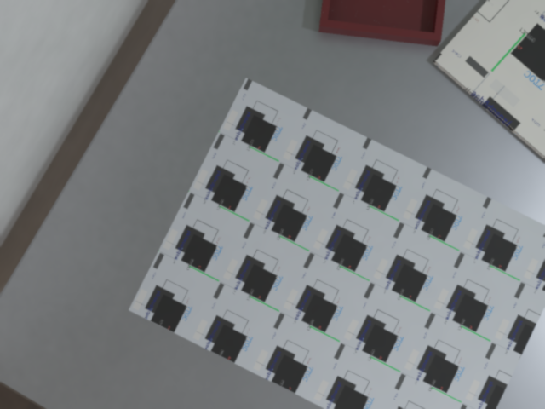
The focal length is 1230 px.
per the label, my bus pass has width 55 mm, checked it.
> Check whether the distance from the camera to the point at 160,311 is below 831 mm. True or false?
False
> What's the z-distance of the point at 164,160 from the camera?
991 mm
